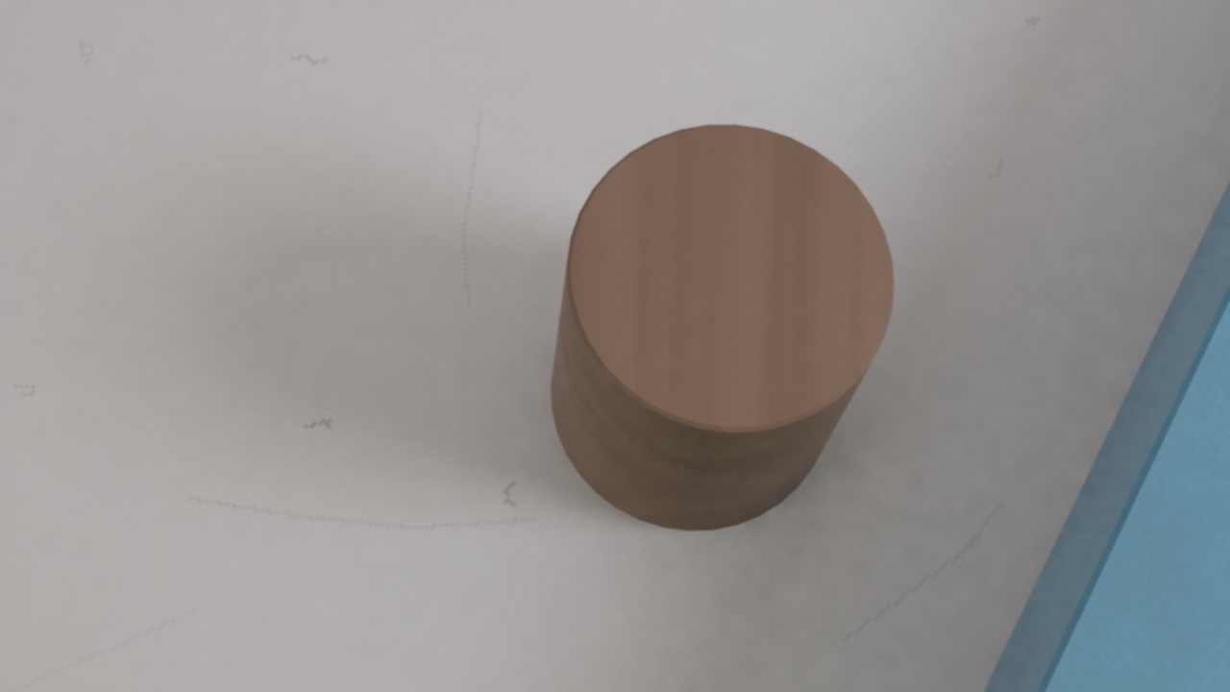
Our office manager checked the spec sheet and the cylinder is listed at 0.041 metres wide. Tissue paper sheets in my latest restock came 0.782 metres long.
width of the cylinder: 0.041 metres
